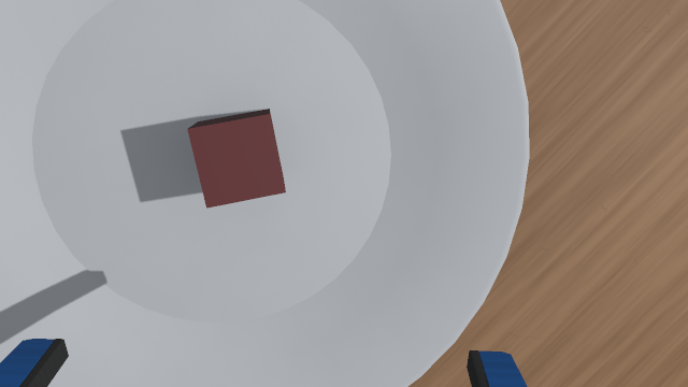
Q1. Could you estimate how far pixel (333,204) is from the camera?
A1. Pixel (333,204) has a depth from the camera of 228 mm.

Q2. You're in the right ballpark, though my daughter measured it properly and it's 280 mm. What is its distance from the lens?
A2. The z-distance from the camera to pixel (333,204) is 280 mm.

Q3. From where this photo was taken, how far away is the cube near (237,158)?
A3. In camera coordinates, the cube near (237,158) has a depth of 231 mm.

